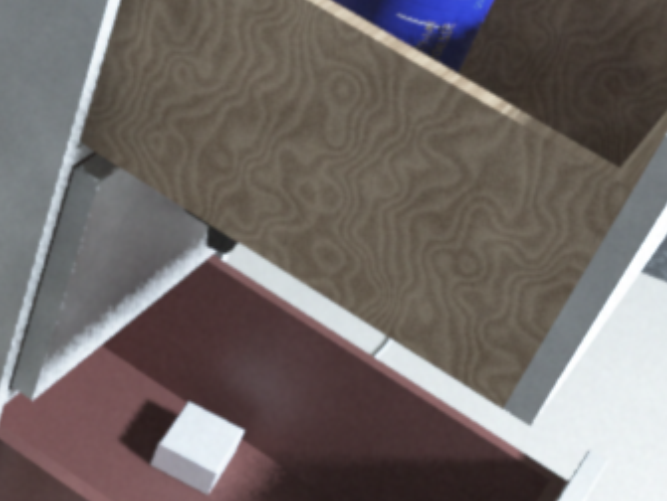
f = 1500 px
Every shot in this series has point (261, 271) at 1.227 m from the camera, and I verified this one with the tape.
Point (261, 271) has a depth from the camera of 1.227 m.
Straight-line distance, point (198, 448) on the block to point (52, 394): 0.111 m.
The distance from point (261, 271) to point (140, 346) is 0.194 m.
